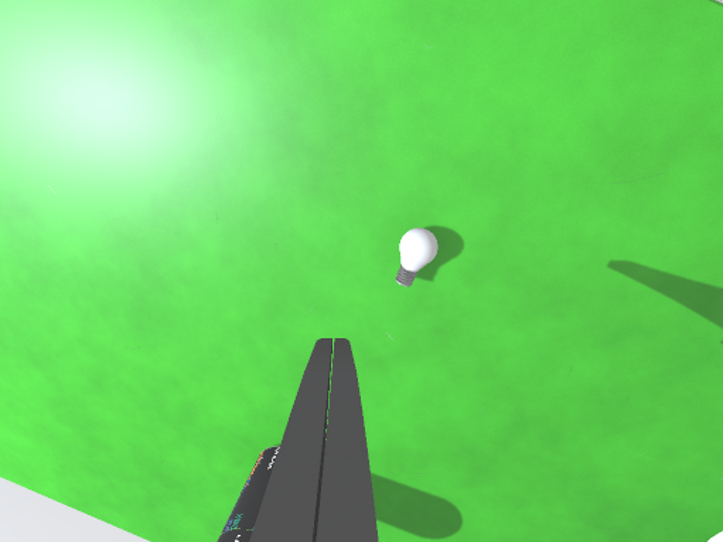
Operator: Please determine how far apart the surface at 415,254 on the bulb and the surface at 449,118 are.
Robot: about 8 cm
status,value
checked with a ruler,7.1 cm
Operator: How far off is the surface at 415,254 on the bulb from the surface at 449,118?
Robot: 7.1 cm
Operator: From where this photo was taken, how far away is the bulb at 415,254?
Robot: about 19.9 cm
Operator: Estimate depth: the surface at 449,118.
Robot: about 19 cm
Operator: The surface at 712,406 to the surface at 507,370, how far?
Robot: about 12.2 cm
